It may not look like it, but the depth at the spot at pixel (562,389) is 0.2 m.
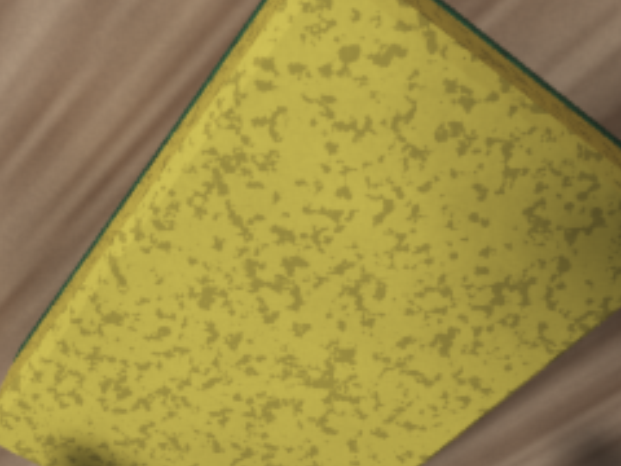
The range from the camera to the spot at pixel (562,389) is 0.2 m.
